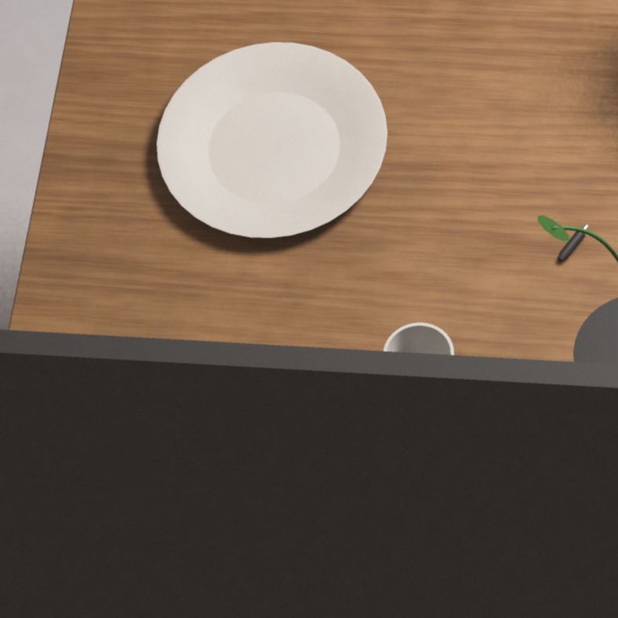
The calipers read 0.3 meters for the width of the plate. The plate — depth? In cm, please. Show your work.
Physical size ≈ 30.0 cm (from the question)
Opposite edges: (158, 139), (386, 139)
Size in pixels = 386 - 158 = 228 px
Focal length ≈ 2690 px
Distance from the camera = focal length * physical size / size in pixels = 2690 * 30.0 / 228 = 353.9 cm
